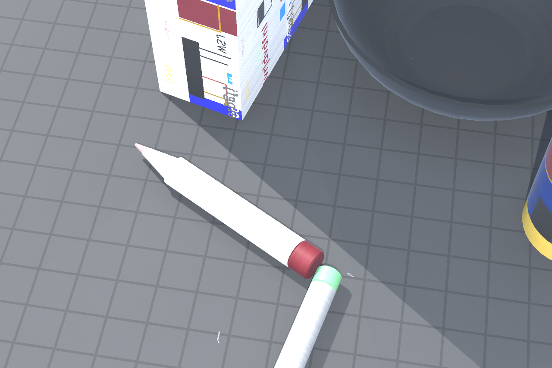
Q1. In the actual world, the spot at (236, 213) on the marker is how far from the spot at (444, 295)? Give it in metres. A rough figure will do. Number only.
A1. 0.13

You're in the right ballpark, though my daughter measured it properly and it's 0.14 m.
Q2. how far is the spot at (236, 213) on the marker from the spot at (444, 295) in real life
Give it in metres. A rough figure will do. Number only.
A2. 0.14

